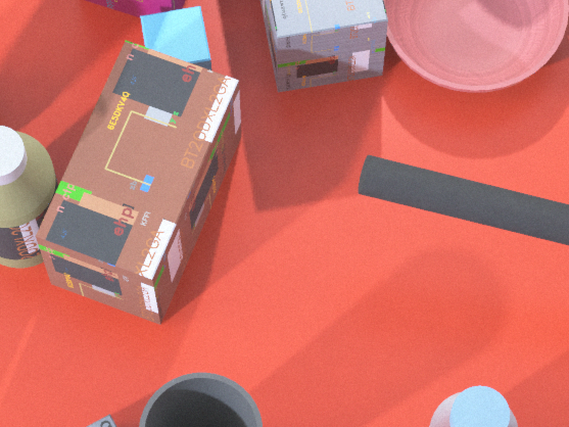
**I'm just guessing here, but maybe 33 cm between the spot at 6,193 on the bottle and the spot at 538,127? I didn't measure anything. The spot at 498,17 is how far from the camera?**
127.3 cm

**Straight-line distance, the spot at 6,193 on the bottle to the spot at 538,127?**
33.1 cm

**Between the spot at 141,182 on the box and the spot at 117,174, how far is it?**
1.4 cm

